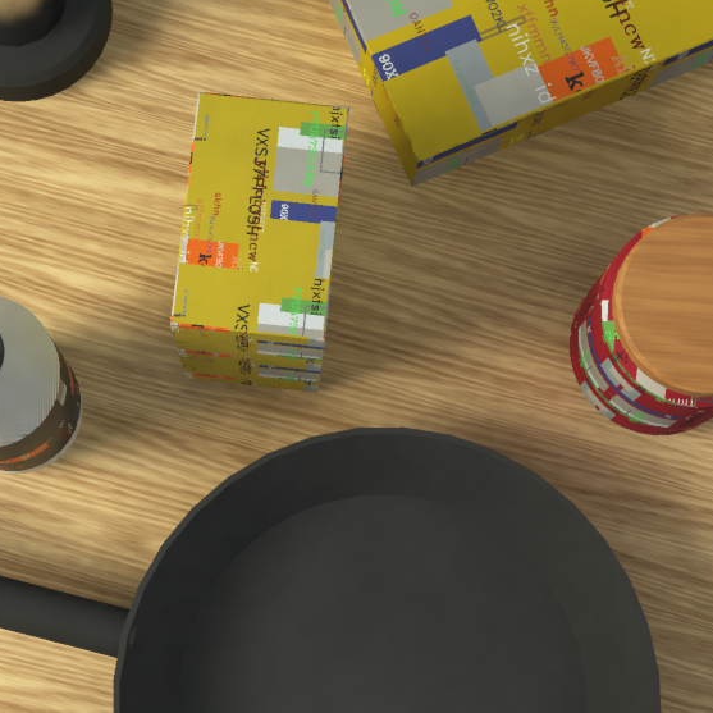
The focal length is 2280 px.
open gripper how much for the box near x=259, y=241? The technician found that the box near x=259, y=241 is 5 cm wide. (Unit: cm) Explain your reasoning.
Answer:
Real size = 5.0 cm (your figure)
There's nothing to calculate: the width is 5.0 cm.
